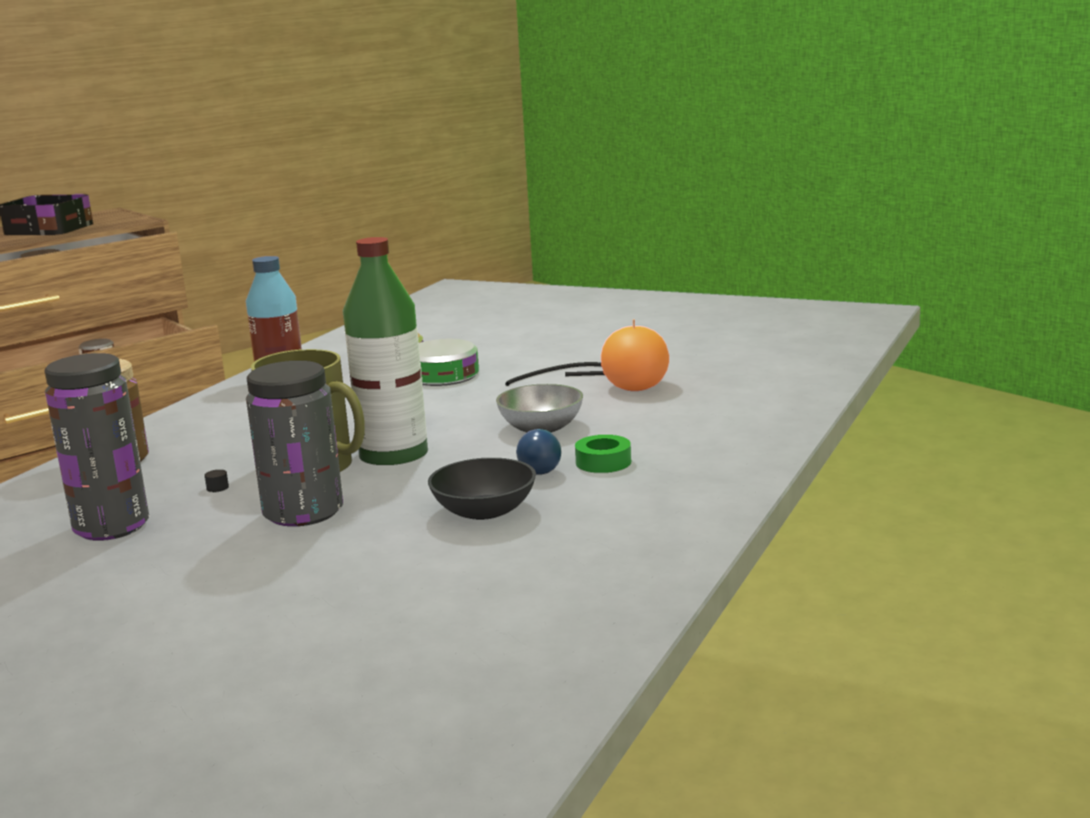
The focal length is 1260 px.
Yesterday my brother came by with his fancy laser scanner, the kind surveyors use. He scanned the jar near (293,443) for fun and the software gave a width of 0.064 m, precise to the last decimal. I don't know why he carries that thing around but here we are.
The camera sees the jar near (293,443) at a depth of 0.969 m.
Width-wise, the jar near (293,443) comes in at 0.064 m.
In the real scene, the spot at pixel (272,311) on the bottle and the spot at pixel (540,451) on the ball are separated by 0.399 m, point to point.
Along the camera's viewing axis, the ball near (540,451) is 1.05 m out.
